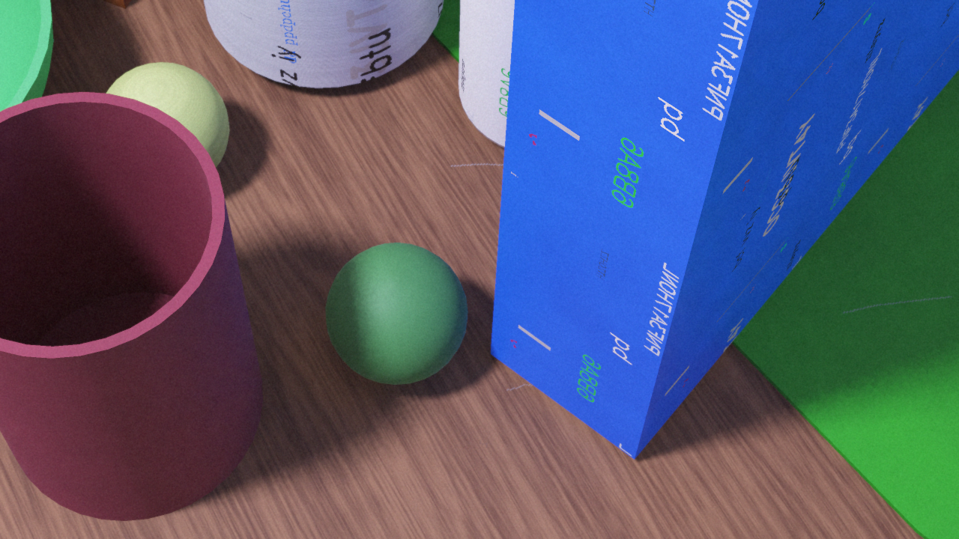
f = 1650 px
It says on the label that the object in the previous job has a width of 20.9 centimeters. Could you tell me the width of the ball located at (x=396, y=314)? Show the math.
Distance ≈ 46.4 cm
Opposite edges: (326, 313), (467, 313)
Size in pixels = 467 − 326 = 141 px
Physical size = distance × size in pixels ÷ focal length = 46.4 × 141 ÷ 1650 = 4.0 cm
